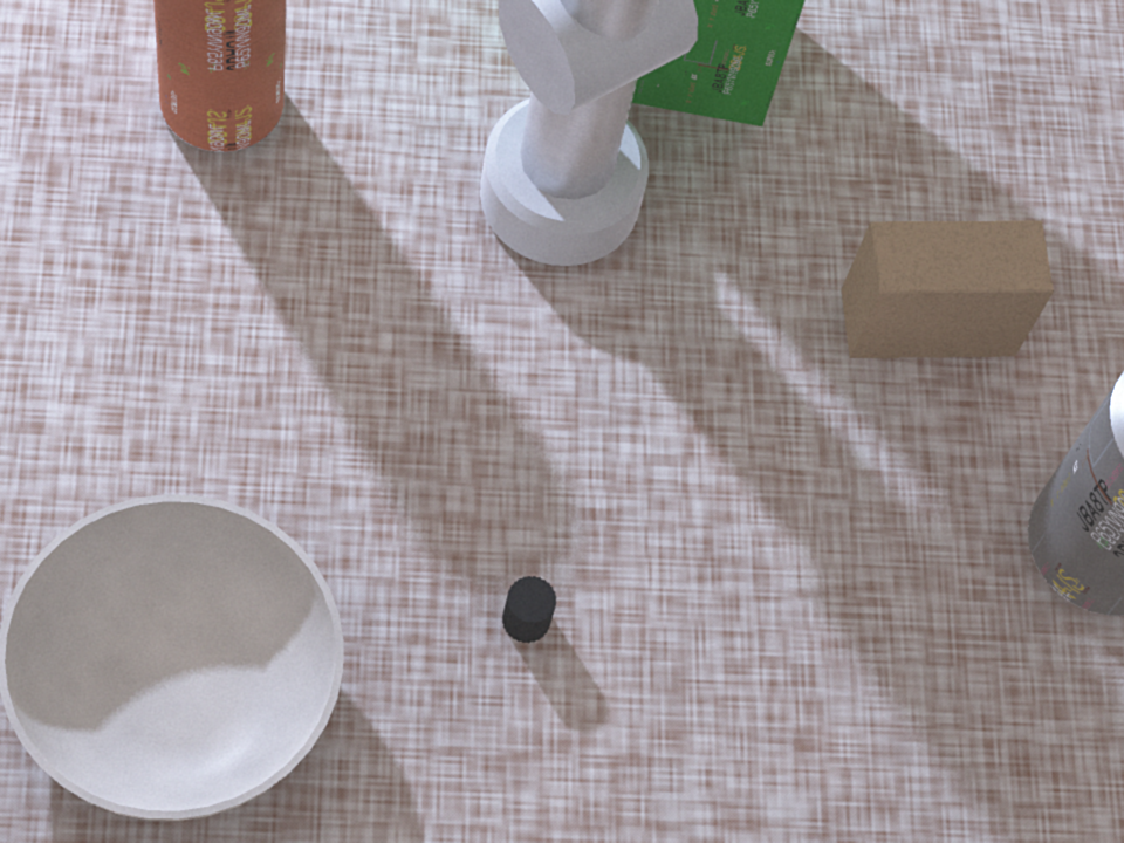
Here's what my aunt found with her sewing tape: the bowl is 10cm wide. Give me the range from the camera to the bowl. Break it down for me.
Physical size ~ 10.0 cm (your figure)
Opposite edges: (30, 563), (310, 749)
Size in pixels = sqrt((310 - 30)**2 + (749 - 563)**2) = 336 px
Focal length ~ 2610 px
Depth = focal length * physical size / size in pixels = 2610 * 10.0 / 336 = 77.7 cm
